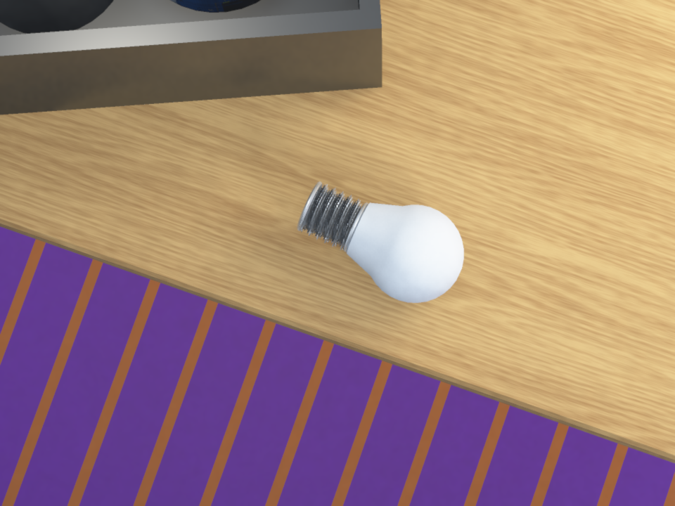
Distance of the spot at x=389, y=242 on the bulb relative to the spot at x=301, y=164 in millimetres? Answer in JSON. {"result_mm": 73}
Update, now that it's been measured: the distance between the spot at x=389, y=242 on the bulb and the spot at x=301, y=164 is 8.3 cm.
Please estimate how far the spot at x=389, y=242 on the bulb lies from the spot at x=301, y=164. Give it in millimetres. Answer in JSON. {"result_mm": 83}
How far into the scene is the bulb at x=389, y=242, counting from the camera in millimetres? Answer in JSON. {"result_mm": 965}
